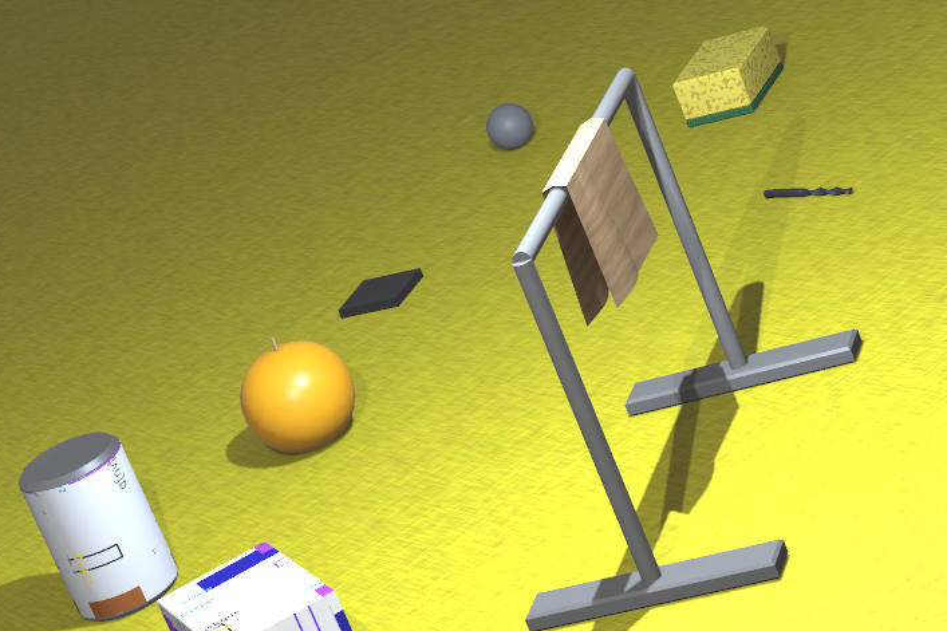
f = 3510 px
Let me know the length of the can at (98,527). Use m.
0.12 m
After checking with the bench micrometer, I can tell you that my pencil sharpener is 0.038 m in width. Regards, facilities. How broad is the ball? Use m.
0.04 m
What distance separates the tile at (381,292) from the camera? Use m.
2.75 m
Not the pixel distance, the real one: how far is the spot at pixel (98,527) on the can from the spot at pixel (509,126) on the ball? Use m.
0.74 m
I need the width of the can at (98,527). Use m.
0.07 m
